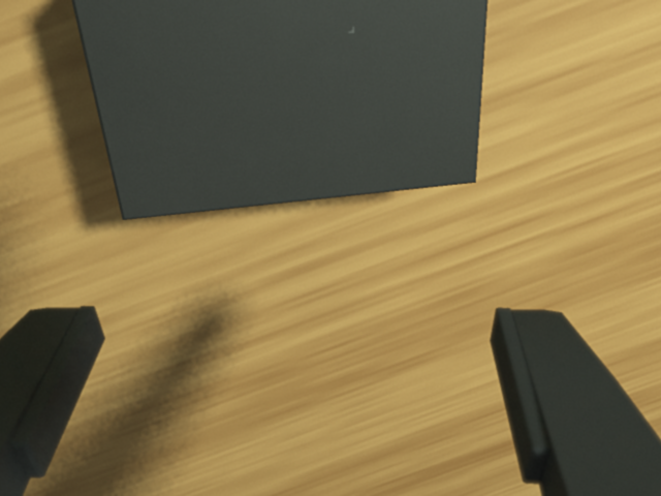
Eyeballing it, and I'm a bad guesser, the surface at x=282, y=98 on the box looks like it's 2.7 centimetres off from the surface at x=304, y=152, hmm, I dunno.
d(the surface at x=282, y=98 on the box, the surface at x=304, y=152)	1.5 centimetres
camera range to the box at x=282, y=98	15.3 centimetres
